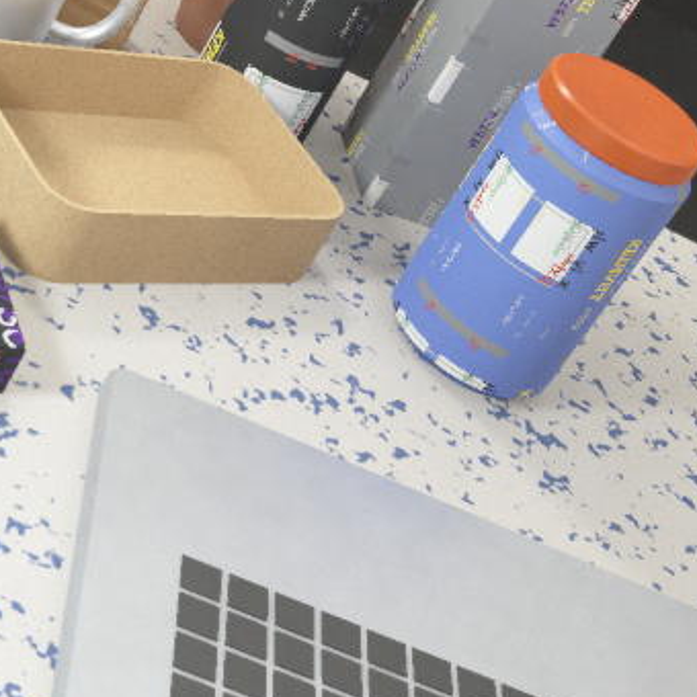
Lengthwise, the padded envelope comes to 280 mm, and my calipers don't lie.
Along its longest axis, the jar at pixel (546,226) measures 164 mm.
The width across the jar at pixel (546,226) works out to 84 mm.
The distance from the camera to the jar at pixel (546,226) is 835 mm.
